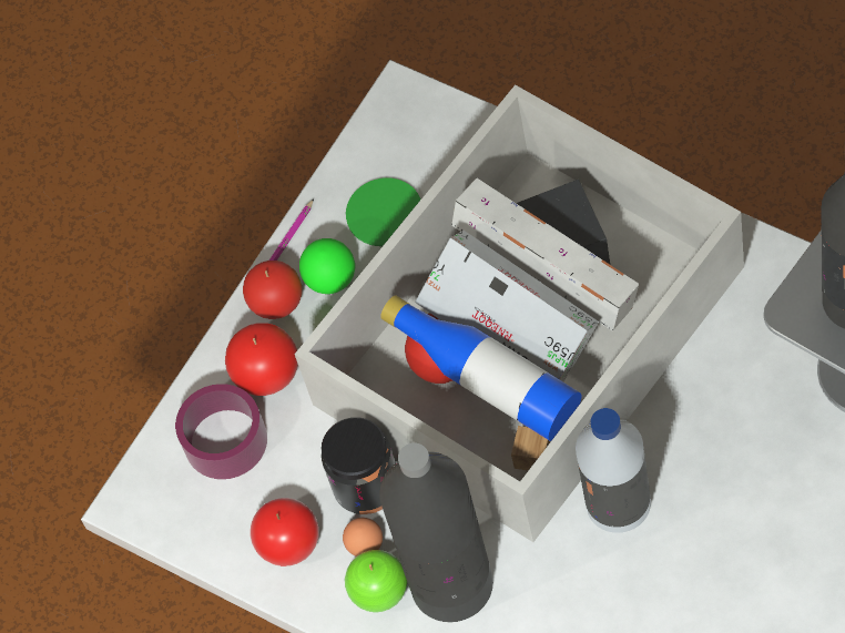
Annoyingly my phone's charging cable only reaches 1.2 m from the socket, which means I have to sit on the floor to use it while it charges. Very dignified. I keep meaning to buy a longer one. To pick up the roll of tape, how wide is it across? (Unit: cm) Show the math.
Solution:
Distance ~ 309.7 cm
Edges: (183, 449), (260, 413)
Apparent size = sqrt((260 - 183)**2 + (449 - 413)**2) = 85 px
Focal length ~ 2870 px
Actual size = distance * apparent size / focal length = 309.7 * 85 / 2870 = 9.2 cm
